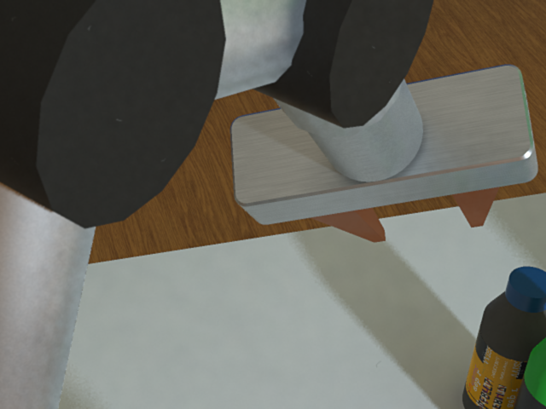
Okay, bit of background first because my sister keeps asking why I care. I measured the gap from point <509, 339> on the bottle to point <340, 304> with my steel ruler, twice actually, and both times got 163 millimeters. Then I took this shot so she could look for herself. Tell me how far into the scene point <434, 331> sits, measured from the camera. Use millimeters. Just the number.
768

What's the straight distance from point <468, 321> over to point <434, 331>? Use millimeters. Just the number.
29

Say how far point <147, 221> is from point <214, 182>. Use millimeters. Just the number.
194

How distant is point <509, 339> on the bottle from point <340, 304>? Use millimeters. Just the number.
163

